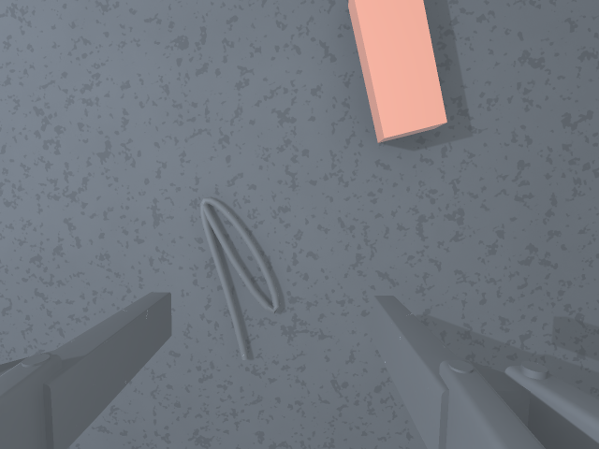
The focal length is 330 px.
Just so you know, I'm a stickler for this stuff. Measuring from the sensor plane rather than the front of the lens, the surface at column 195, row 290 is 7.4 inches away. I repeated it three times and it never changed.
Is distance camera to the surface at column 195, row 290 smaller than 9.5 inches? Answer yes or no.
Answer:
yes
